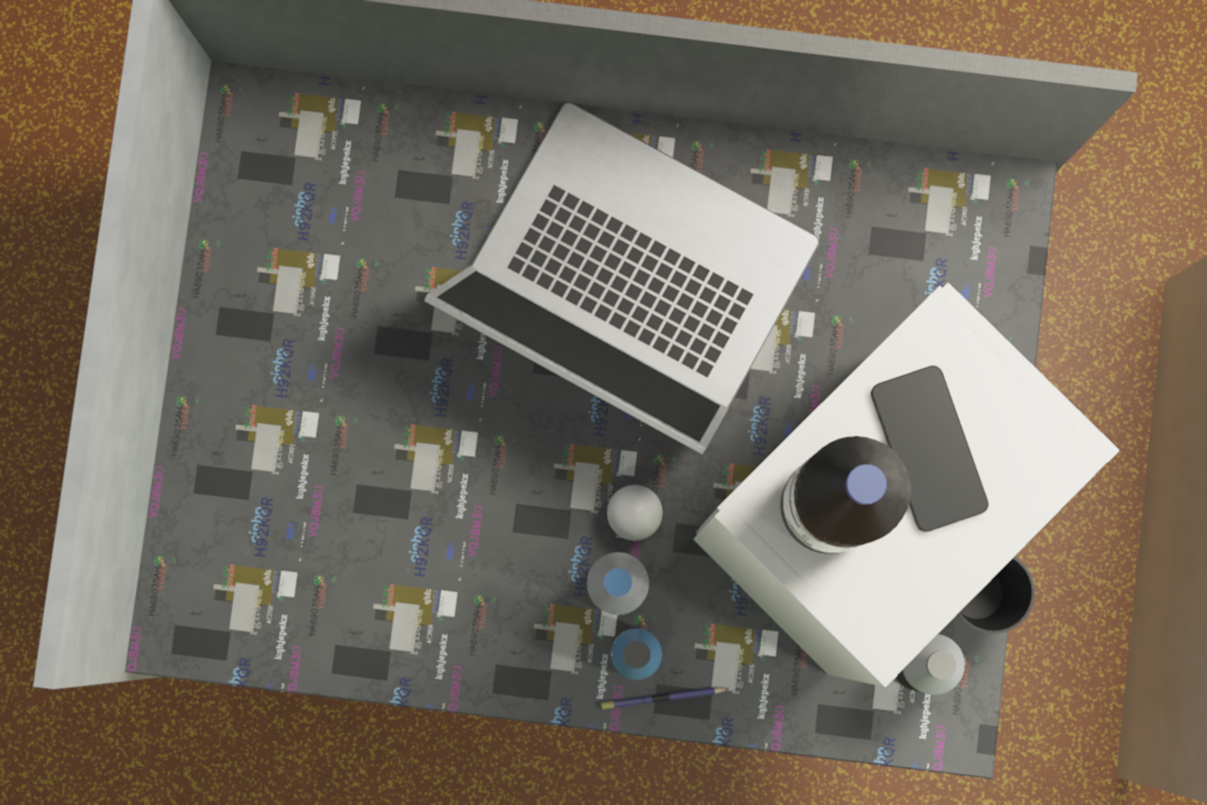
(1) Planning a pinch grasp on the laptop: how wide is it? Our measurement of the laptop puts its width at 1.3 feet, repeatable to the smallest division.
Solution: 1.3 feet.
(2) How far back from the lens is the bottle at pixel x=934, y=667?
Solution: 9.3 feet.
